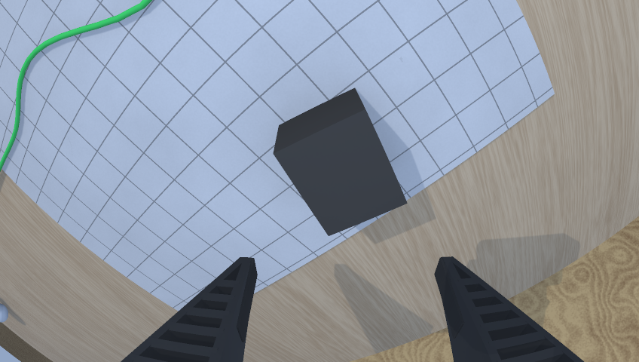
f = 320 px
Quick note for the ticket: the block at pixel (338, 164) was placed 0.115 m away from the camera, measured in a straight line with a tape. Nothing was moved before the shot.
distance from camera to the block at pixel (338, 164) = 0.115 m
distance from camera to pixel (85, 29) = 0.101 m
